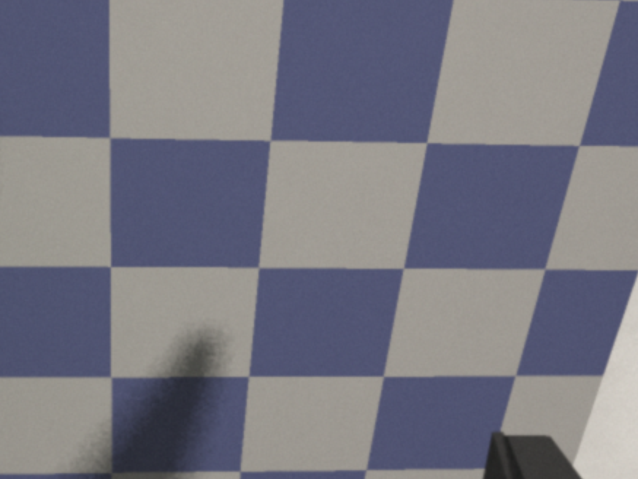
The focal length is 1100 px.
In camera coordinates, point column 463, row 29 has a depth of 20.2 cm.
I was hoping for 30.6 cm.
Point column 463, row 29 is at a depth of 20.2 cm.
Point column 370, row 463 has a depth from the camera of 26.6 cm.
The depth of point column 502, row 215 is 22.8 cm.
